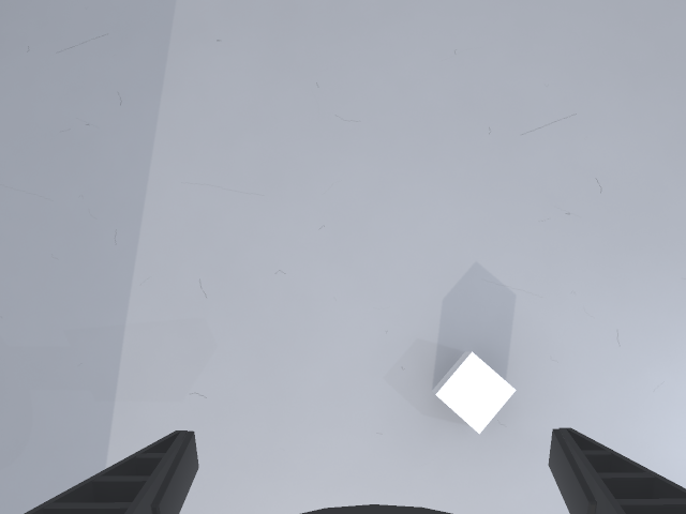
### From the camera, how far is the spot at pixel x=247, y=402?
27.5 cm

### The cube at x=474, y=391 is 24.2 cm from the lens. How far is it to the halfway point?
12.1 cm

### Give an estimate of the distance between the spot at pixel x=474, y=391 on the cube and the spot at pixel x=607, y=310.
8.3 cm

